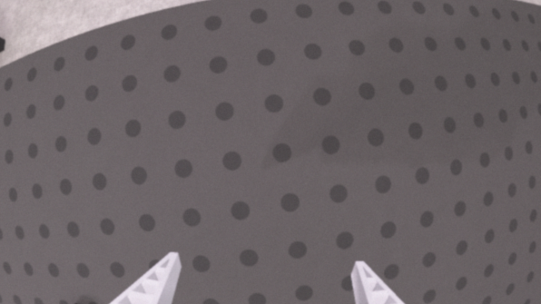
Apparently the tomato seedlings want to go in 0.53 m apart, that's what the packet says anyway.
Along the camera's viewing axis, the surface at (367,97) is 0.19 m out.
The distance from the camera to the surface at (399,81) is 0.19 m.
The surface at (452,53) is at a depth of 0.19 m.
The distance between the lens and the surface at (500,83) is 0.19 m.
